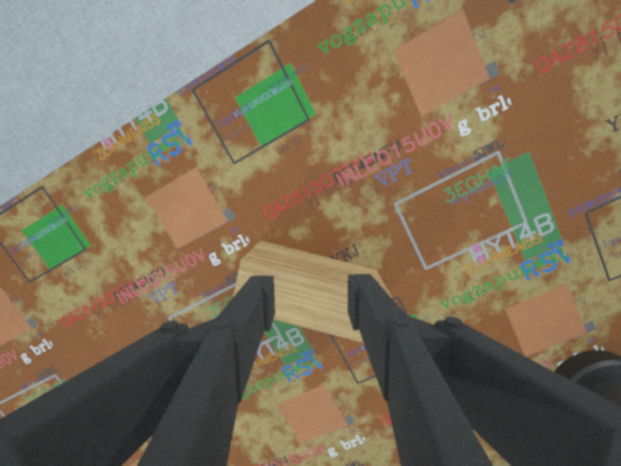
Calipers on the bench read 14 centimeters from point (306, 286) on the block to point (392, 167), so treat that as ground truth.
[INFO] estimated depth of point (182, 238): 27.9 centimeters.
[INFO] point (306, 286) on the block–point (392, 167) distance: 14 centimeters.
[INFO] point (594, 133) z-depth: 23.8 centimeters.
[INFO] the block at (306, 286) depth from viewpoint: 21.2 centimeters.
